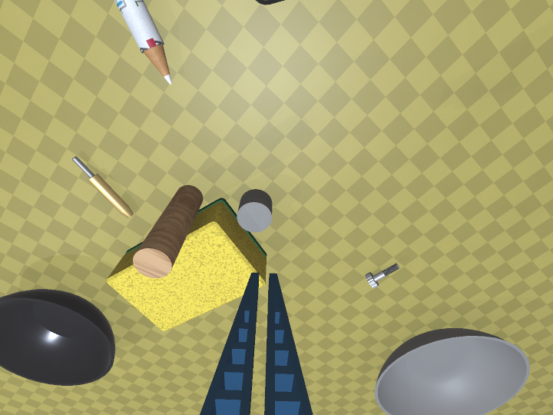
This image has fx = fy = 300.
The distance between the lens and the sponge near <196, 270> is 0.226 m.
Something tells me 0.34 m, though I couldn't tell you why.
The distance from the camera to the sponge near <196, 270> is 0.226 m.
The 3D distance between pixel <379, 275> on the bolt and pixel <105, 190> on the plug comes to 0.24 m.
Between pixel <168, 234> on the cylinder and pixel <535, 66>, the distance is 0.259 m.
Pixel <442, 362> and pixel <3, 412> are 0.556 m apart.
